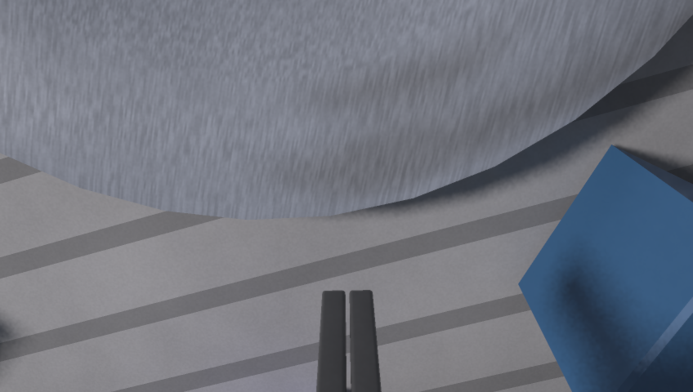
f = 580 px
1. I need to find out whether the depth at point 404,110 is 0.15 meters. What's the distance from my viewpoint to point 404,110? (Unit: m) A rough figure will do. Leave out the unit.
0.13
